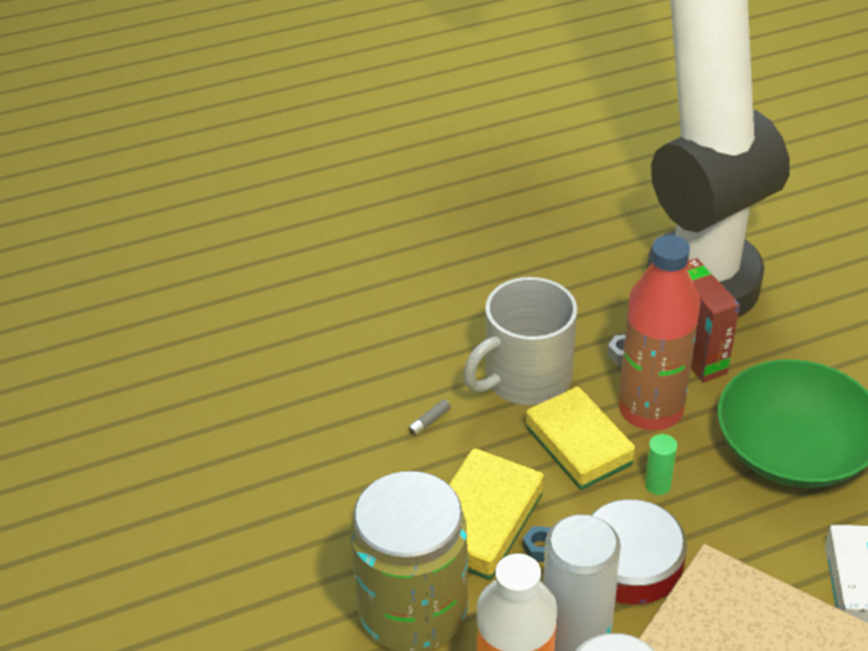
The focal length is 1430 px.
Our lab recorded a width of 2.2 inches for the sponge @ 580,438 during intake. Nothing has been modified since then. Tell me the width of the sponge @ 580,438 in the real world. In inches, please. 2.2 inches
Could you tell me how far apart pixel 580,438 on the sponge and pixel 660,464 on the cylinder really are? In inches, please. 2.9 inches
